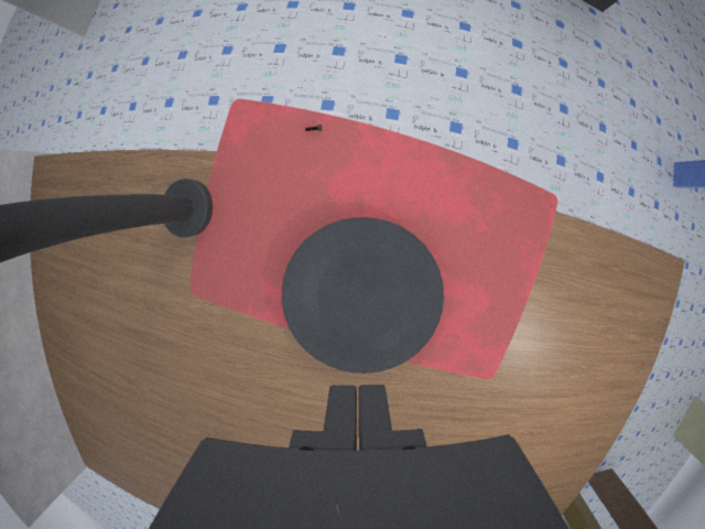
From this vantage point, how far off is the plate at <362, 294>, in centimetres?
Somewhere near 42.4 centimeters.
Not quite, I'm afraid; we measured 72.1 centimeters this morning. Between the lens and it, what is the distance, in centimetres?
It's 72.1 centimeters away.
